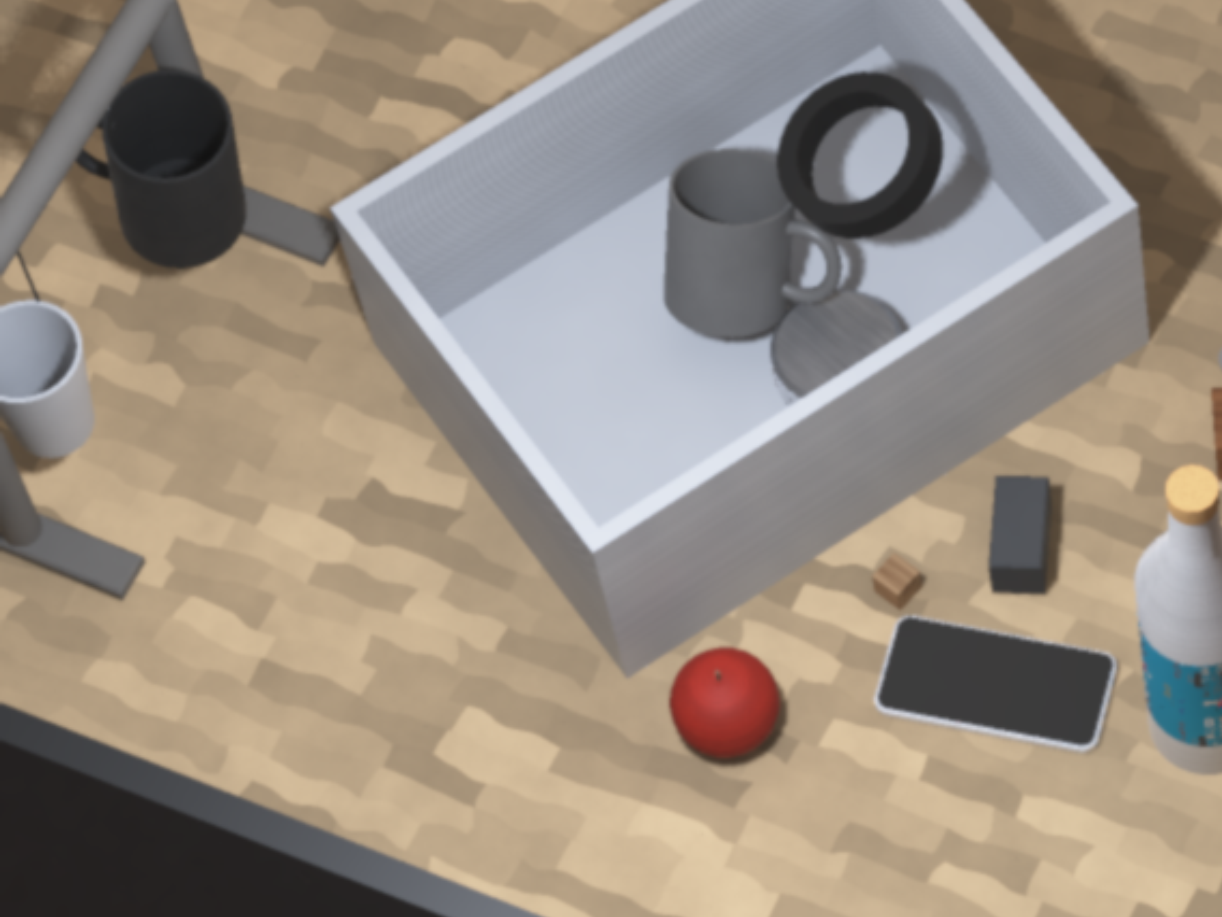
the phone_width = 7 centimeters
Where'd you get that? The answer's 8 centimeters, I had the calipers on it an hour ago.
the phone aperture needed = 8 centimeters
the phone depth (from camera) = 426 centimeters
